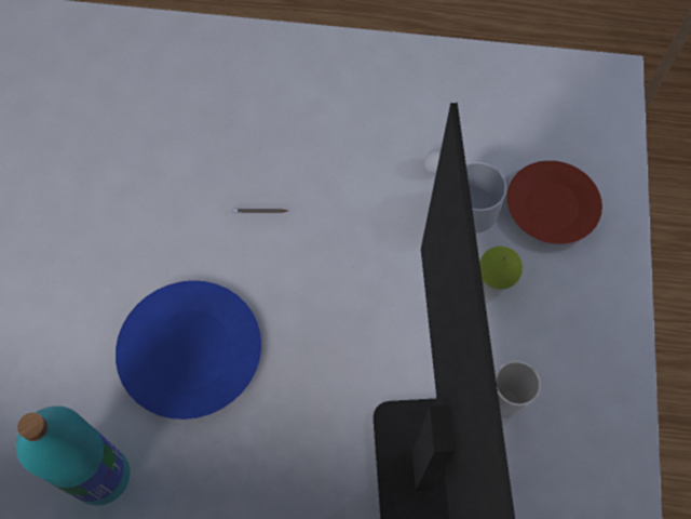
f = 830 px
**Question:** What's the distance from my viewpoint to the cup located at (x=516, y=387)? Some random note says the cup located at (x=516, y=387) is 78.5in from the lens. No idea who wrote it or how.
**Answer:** About 50.3in

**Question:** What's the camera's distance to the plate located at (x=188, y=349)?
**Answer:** About 52.2in

